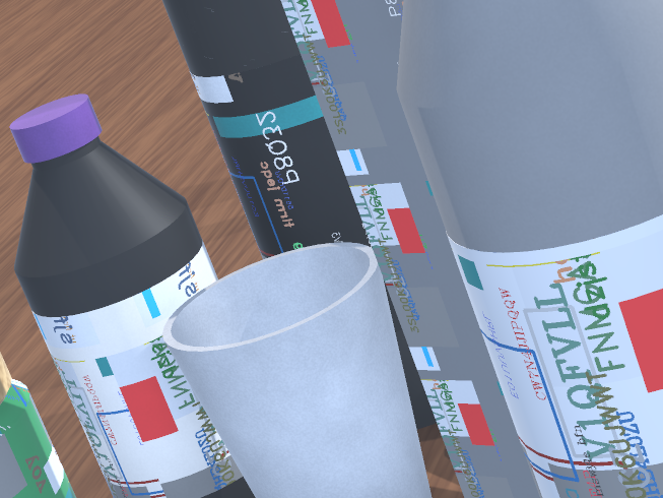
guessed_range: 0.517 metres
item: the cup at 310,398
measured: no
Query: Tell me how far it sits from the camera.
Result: Depth: 0.633 metres.
